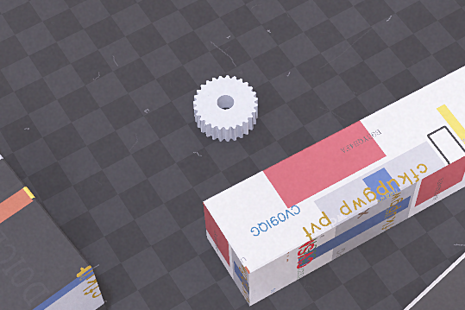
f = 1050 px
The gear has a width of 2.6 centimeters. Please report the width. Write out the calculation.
True size ≈ 2.6 cm (given)
Answer: 2.6 cm
